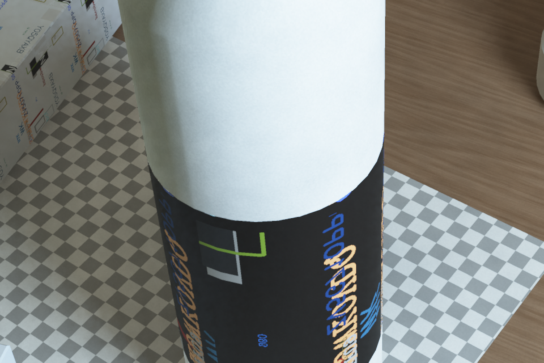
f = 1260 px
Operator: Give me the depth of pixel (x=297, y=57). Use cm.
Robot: 38.2 cm.
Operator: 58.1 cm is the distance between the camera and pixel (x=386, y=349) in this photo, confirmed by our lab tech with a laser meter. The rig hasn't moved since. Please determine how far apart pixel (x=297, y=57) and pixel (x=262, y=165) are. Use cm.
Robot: 4.6 cm.
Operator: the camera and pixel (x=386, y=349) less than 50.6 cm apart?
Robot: No.
